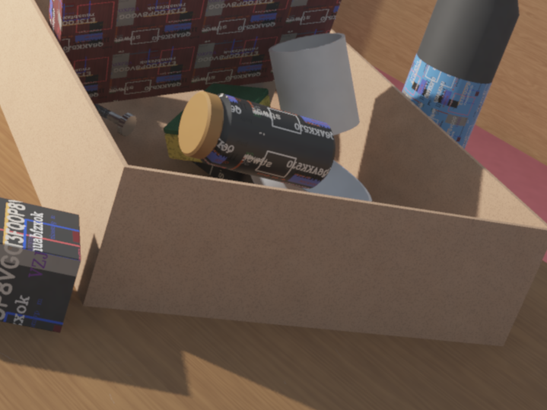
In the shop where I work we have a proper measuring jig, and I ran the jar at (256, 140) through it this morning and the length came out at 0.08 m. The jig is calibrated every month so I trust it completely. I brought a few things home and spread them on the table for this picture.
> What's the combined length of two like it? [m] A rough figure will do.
That comes to 0.16 m.
